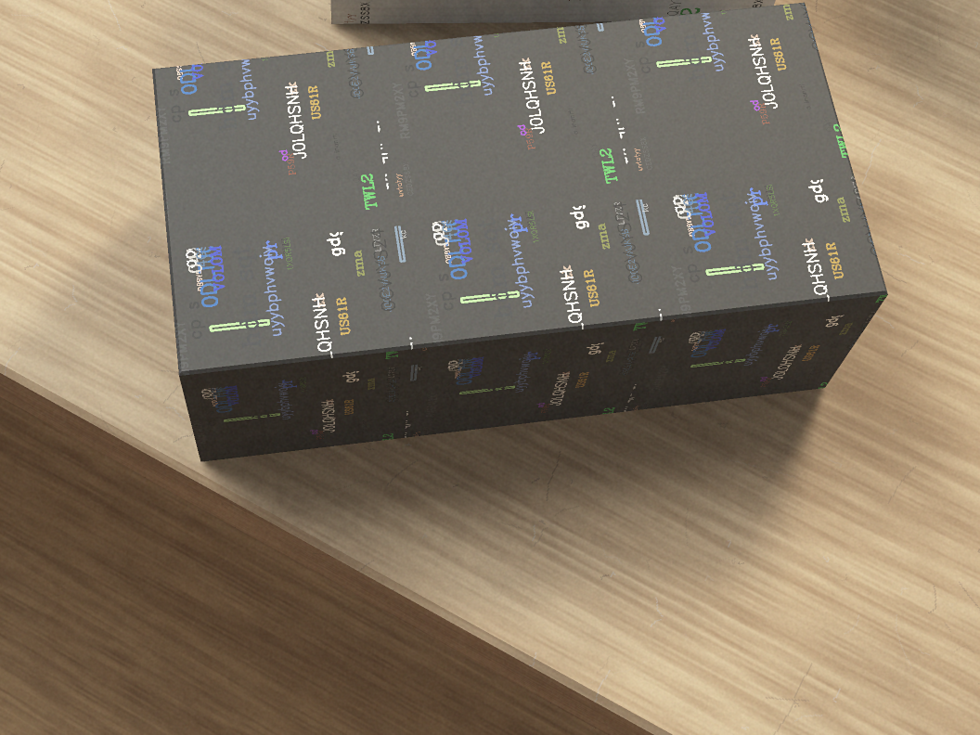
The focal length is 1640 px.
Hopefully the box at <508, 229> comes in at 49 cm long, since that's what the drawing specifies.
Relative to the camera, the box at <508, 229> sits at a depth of 42.8 cm.
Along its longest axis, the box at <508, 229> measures 18.2 cm.
